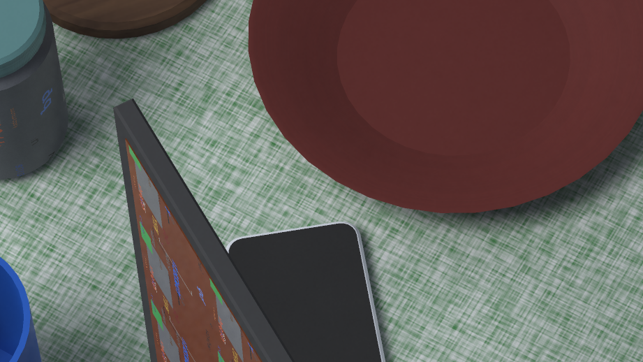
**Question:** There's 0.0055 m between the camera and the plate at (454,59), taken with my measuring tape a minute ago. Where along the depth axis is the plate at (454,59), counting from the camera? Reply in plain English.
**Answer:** It looks closer to 1.7 m, so I'd double-check that 0.0055 m.

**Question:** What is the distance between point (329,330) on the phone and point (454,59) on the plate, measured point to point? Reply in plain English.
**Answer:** approx 0.17 m

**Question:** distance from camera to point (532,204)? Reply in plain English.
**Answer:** Roughly 1.66 m from the viewpoint.

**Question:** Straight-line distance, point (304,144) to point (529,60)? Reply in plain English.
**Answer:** 0.13 m or so.

